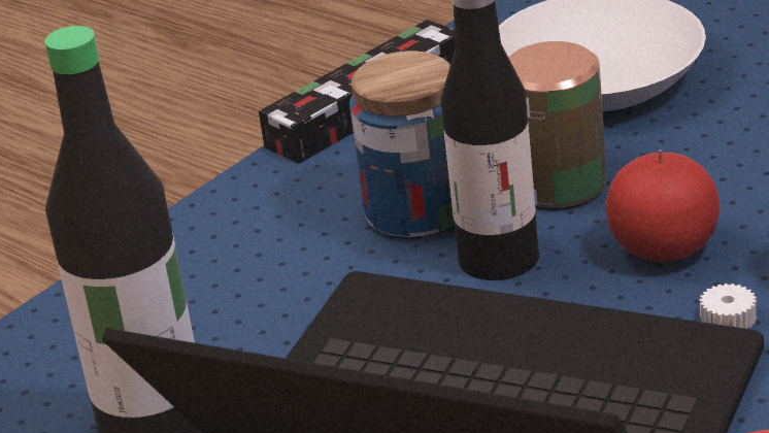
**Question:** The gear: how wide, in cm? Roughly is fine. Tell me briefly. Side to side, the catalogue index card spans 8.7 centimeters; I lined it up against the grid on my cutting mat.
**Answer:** Looks like 4 centimeters.

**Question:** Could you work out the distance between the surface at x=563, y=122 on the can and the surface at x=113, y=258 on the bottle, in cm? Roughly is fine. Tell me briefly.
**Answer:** ~40 centimeters

